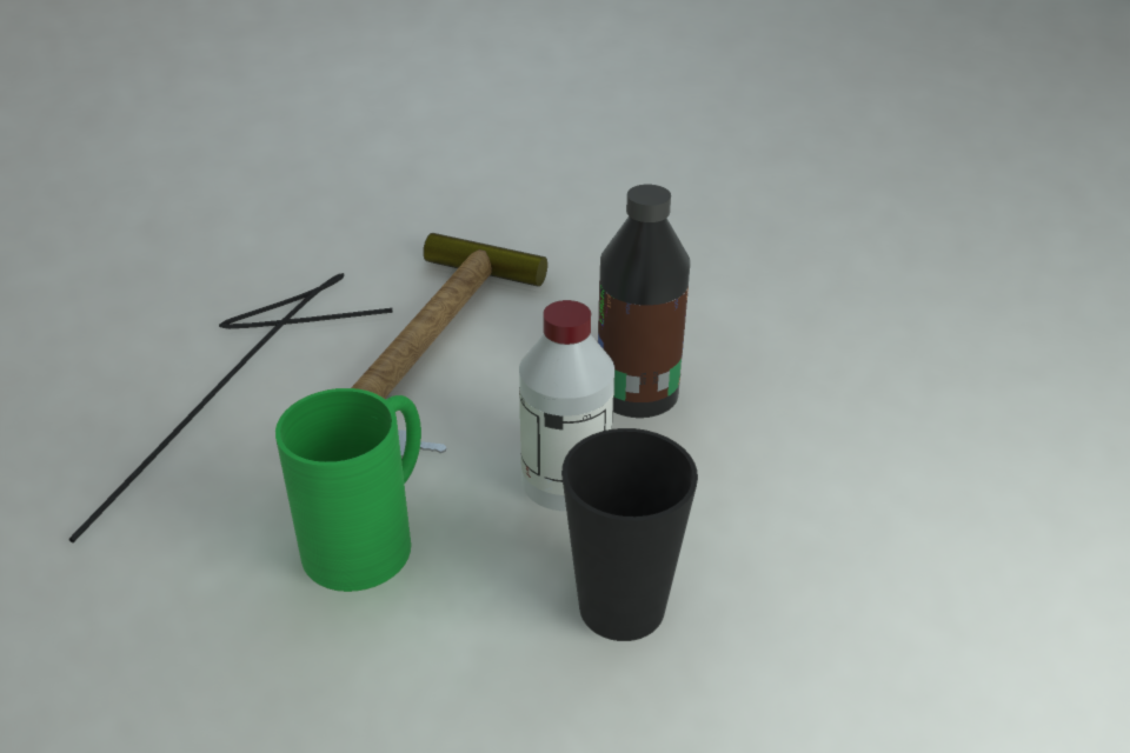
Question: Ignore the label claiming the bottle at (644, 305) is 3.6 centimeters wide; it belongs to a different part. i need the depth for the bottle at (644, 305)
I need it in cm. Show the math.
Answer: Real size ≈ 6.1 cm
Opposite edges: (599, 298), (686, 303)
Apparent size = √((686 - 599)² + (303 - 298)²) = 87 px
Focal length ≈ 1090 px
Distance from the camera = focal length × real size / apparent size = 1090 × 6.1 / 87 = 76.4 cm
